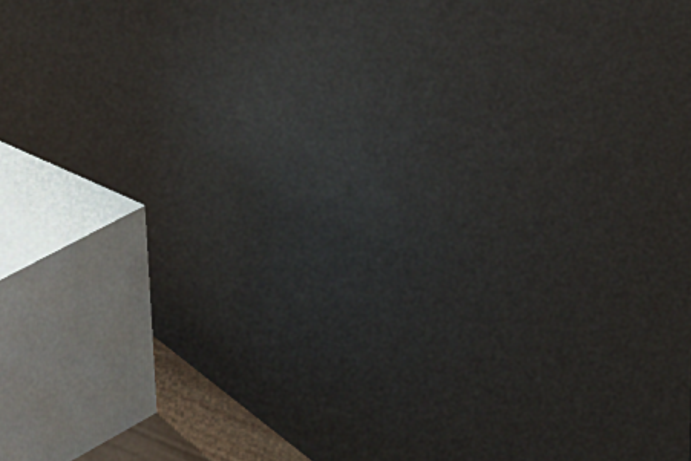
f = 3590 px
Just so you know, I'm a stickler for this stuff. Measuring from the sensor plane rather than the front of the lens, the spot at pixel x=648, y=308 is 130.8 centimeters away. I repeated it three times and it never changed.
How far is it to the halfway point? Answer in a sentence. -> That comes to 65.4 centimeters.
